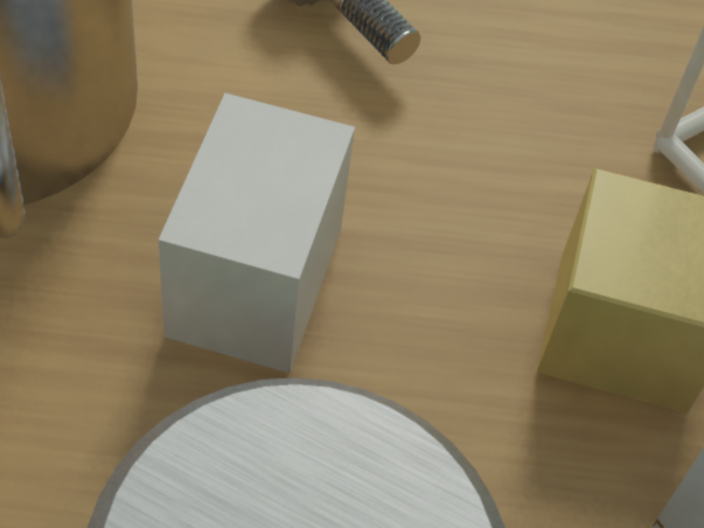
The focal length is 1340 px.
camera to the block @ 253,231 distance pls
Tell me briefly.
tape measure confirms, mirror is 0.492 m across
Approximately 0.295 m.

